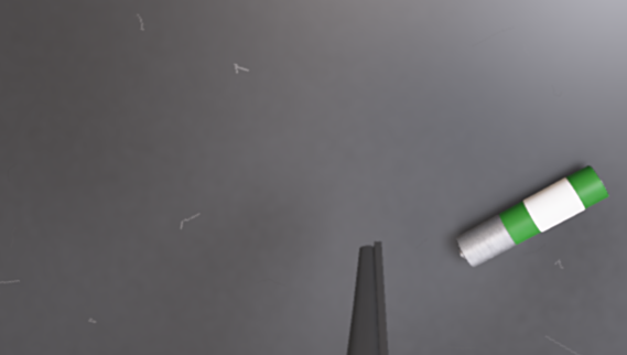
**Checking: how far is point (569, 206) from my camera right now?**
approximately 0.15 m

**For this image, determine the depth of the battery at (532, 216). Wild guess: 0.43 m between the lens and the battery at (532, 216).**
approximately 0.15 m

